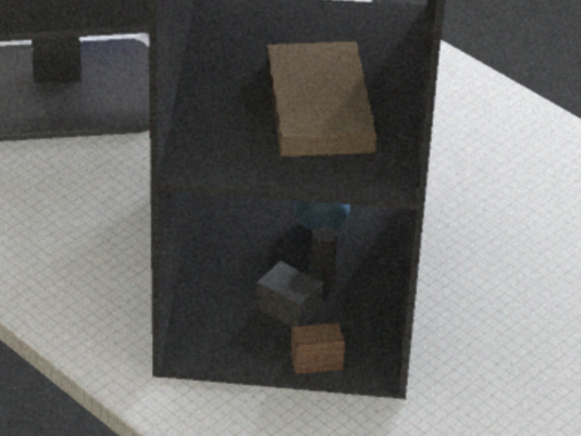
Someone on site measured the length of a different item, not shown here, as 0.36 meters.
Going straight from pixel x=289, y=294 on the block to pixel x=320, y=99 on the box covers 0.23 meters.
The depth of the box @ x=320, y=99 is 1.94 meters.
